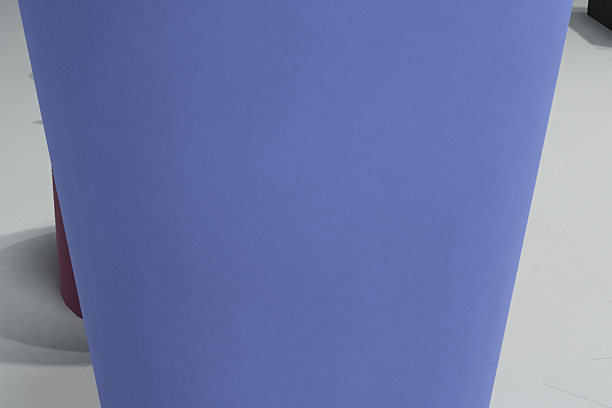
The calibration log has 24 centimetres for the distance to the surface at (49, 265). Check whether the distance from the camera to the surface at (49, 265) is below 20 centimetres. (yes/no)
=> no
